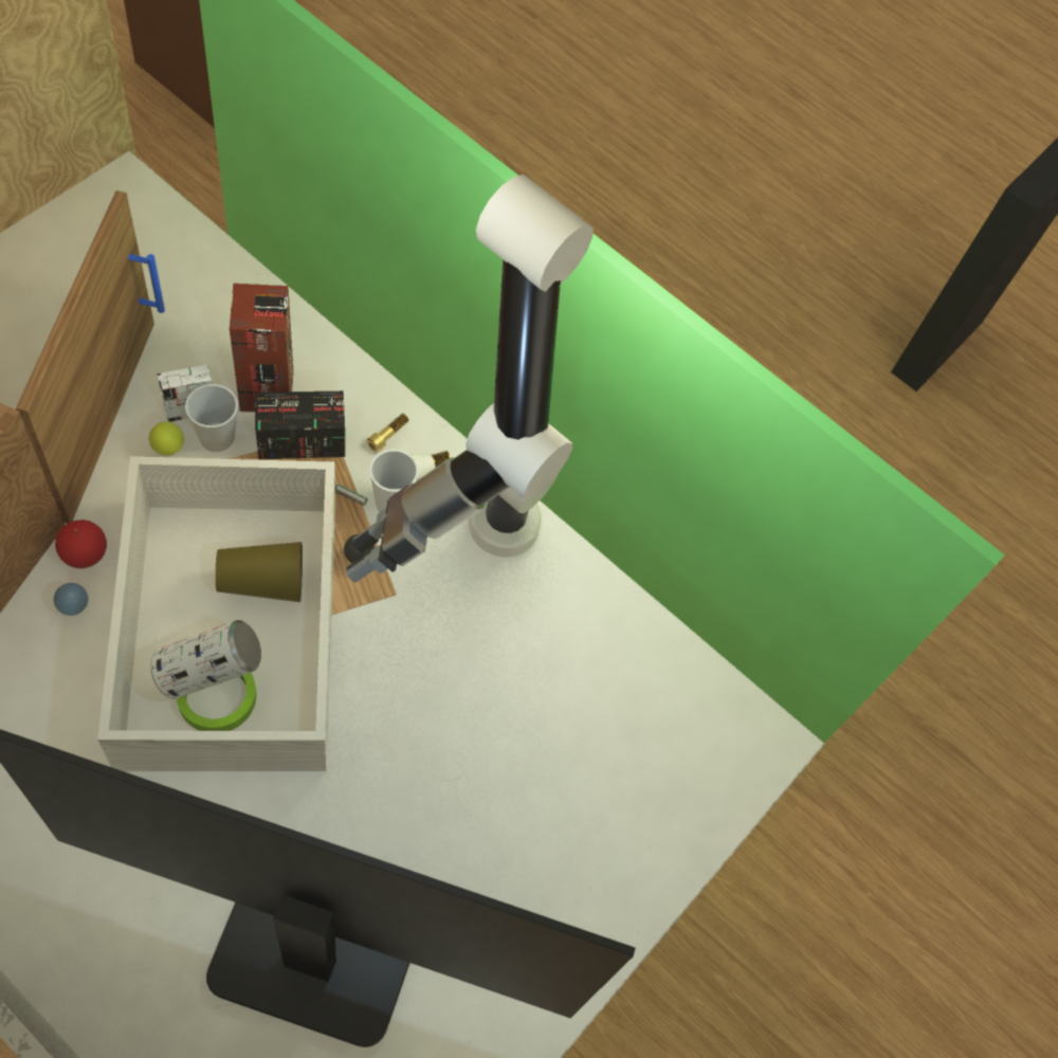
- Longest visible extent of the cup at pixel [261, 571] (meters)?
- 0.11 metres
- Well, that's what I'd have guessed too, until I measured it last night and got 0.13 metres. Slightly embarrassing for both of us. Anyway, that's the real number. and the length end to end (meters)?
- 0.13 metres
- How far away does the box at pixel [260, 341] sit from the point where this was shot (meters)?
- 2.07 metres
